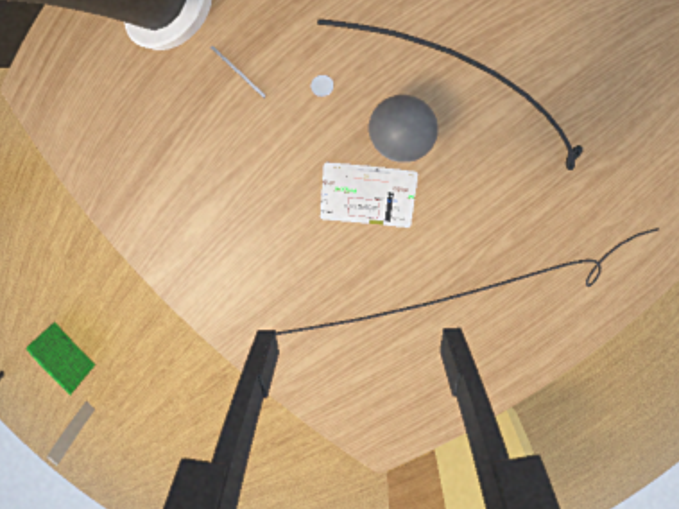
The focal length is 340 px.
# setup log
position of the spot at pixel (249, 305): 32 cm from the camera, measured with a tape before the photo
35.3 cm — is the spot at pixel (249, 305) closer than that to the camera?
yes

